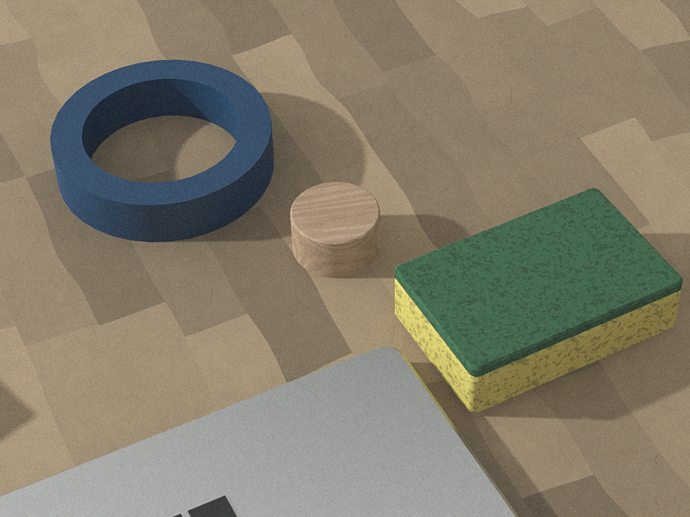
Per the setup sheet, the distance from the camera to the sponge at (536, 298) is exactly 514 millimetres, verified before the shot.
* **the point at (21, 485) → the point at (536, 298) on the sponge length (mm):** 167
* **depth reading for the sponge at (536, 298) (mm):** 514
